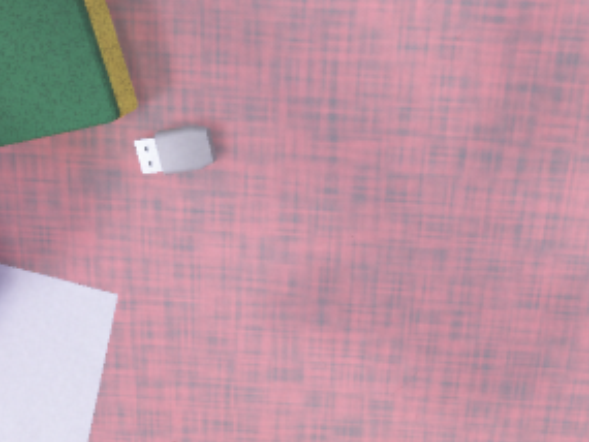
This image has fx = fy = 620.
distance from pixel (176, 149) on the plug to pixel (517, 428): 200 mm.
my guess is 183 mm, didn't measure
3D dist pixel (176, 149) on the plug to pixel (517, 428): 200 mm.
